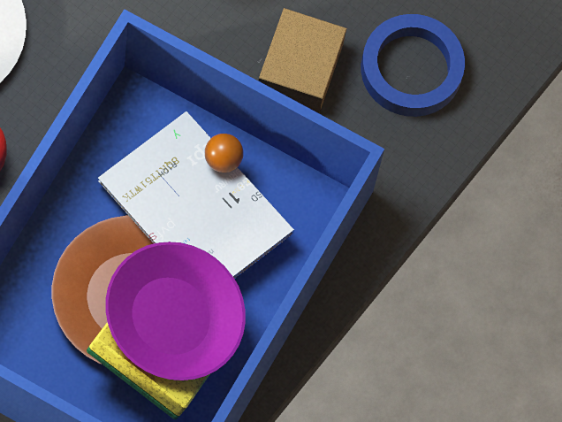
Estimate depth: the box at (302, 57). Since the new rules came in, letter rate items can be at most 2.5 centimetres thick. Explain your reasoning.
Real size ≈ 6.9 cm
Endpoints: (269, 49), (333, 71)
Size in the image = √((333 - 269)² + (71 - 49)²) = 68 px
Focal length ≈ 3670 px
Depth = focal length × real size / size in the image = 3670 × 6.9 / 68 = 372.4 cm
